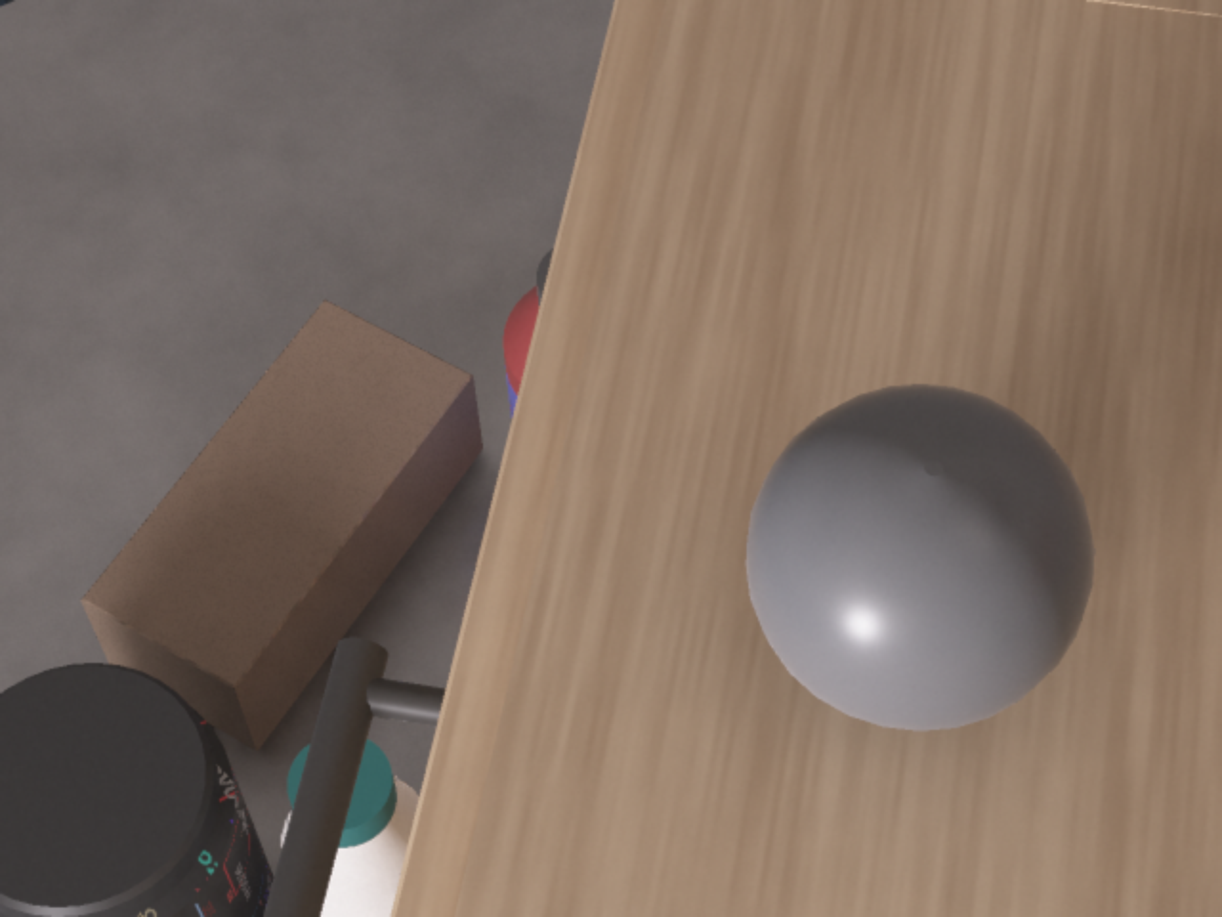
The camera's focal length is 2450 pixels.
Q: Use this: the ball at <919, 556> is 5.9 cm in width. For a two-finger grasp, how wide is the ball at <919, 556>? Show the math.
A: Real size ≈ 5.9 cm (as stated)
No estimate is needed, so the answer is 5.9 cm.
